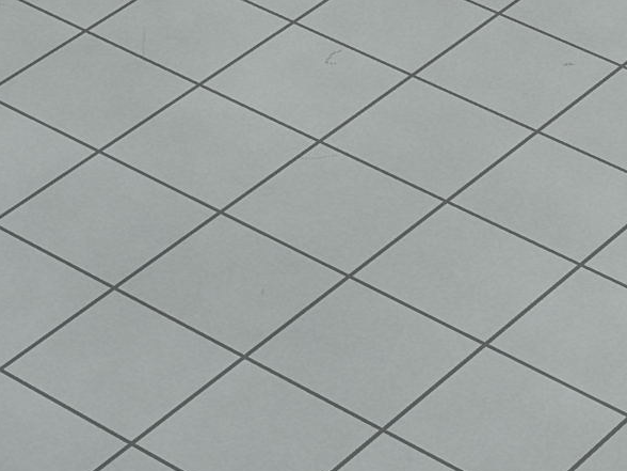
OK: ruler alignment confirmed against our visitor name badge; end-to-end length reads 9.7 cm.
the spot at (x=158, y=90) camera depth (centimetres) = 51.7
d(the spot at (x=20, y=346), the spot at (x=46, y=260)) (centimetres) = 2.3
